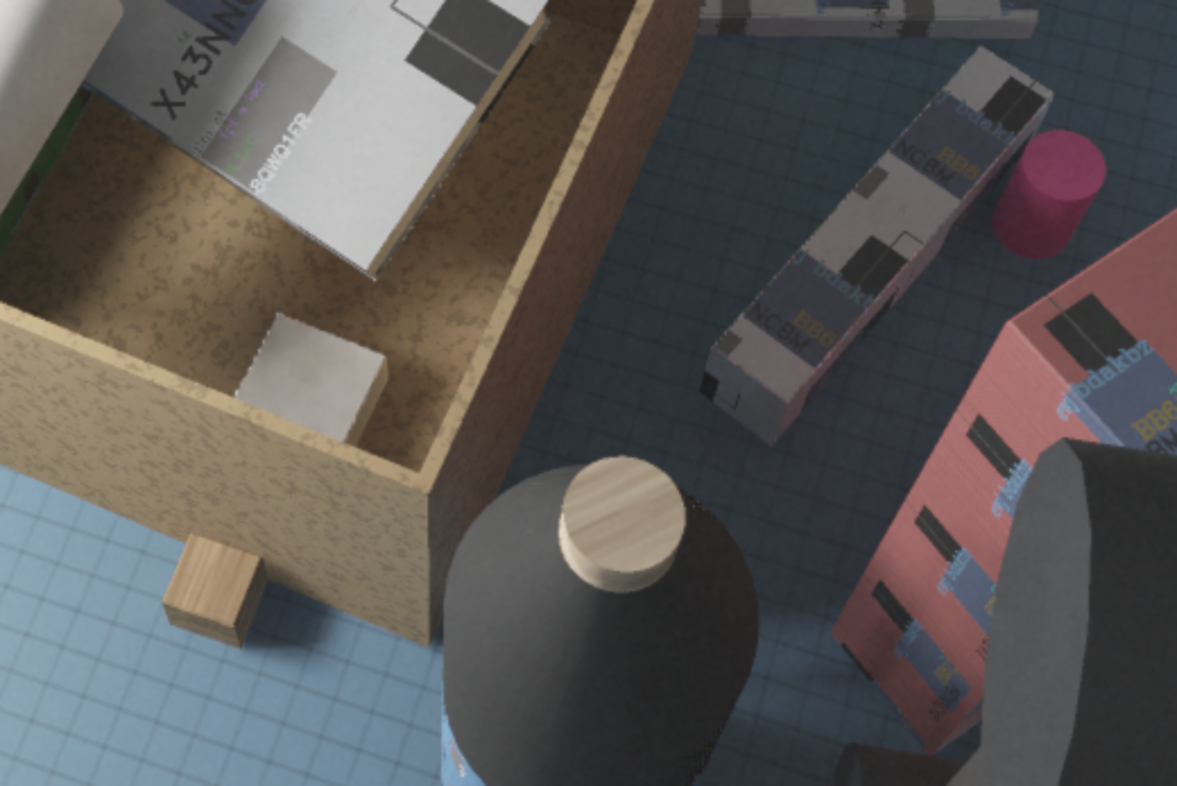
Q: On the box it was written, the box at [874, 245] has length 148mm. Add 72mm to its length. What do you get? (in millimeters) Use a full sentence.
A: That would be 220mm.
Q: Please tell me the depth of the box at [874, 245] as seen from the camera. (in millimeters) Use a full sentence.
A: The range from the camera to the box at [874, 245] is 651mm.
